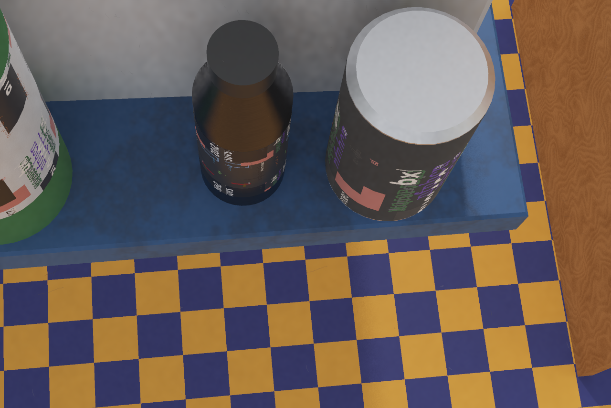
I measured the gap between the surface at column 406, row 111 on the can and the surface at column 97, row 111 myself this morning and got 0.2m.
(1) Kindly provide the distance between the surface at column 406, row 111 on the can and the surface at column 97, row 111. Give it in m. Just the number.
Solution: 0.2
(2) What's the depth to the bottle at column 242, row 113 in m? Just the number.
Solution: 0.422
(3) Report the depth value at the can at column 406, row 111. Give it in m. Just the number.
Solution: 0.415
